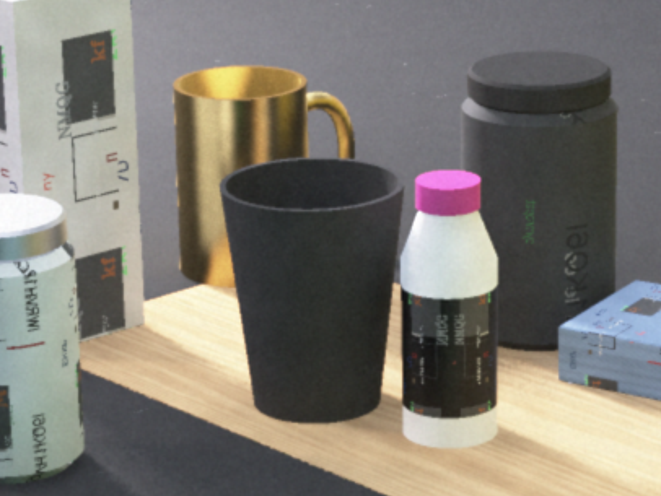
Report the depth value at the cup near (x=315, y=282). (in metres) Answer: 1.38 metres or so.
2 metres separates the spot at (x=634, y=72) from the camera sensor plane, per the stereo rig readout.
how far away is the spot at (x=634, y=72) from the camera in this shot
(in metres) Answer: Using the given value, 2 metres.
